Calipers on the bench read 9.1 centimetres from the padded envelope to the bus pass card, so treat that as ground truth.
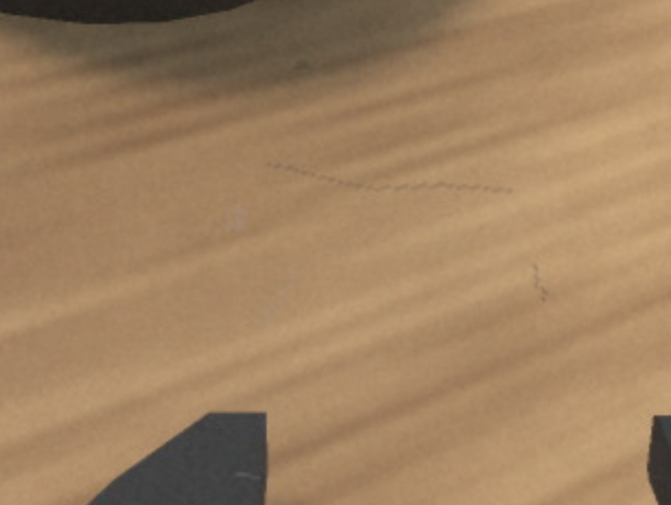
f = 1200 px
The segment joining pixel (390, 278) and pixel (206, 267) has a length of 2 centimetres.
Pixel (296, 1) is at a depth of 13.5 centimetres.
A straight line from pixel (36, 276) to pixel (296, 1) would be 4.5 centimetres long.
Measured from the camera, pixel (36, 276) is 11.2 centimetres away.
